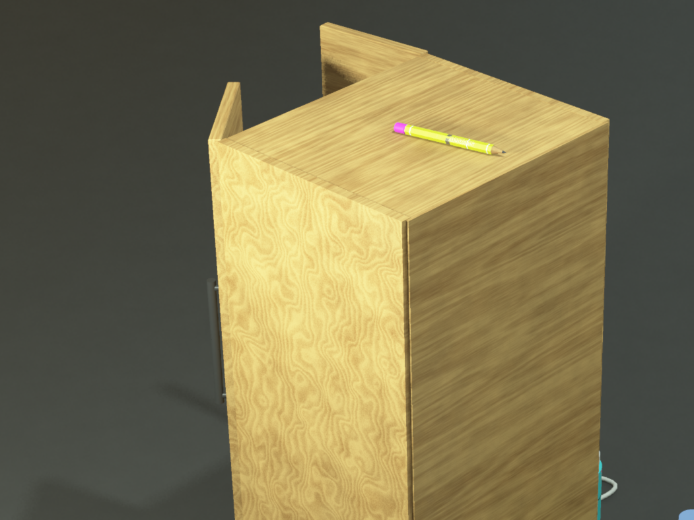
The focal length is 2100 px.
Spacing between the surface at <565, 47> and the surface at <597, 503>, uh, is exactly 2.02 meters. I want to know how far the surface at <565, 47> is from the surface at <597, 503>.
2.02 meters

